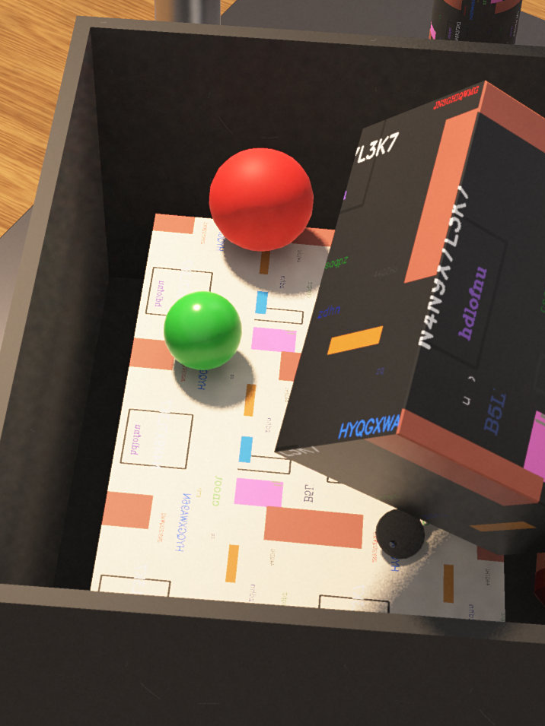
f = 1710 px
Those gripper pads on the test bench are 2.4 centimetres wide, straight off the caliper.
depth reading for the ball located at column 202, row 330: 91 centimetres.
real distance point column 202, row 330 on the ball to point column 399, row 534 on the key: 15 centimetres.
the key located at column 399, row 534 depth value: 86 centimetres.
